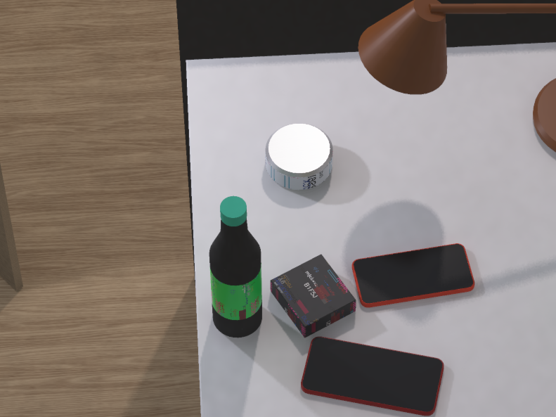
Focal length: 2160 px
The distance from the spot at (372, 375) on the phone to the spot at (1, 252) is 1.03m.
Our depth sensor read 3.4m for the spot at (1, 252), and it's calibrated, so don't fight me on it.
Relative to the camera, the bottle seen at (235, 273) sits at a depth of 2.47m.
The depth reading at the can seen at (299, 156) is 2.69m.
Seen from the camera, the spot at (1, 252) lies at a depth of 3.4m.
